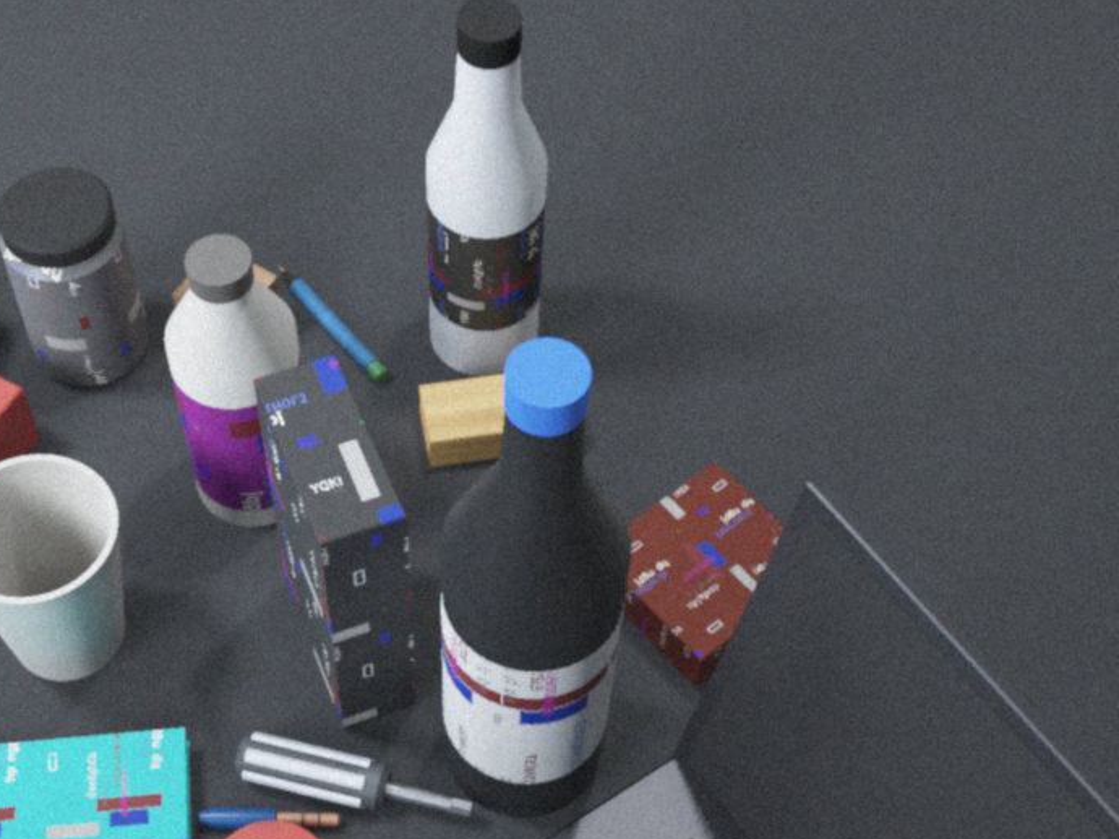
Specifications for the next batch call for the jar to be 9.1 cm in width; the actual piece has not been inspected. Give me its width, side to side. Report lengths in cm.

roughly 6.1 cm

